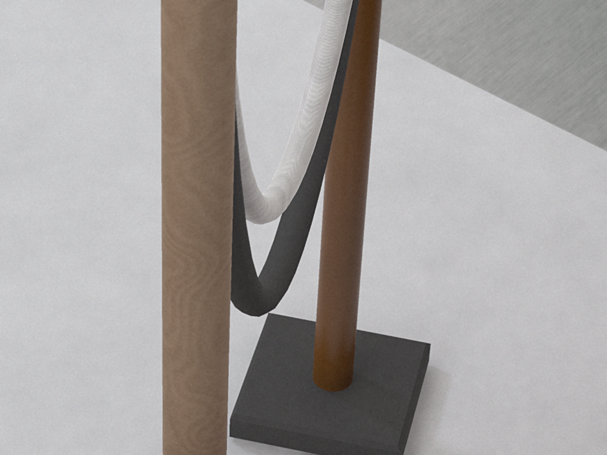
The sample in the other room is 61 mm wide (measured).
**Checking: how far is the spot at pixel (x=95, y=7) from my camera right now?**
That's 1171 mm.

